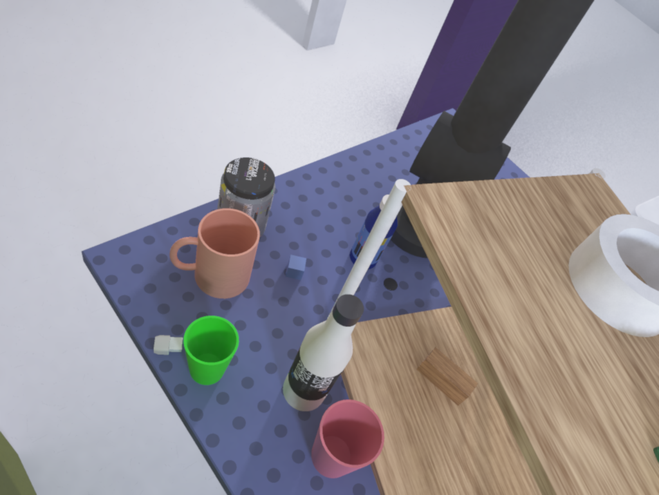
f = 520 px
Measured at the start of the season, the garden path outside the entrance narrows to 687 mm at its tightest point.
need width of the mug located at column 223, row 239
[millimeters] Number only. 124
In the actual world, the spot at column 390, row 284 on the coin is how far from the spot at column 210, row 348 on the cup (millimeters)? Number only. 318
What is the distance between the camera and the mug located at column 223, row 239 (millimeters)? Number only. 791
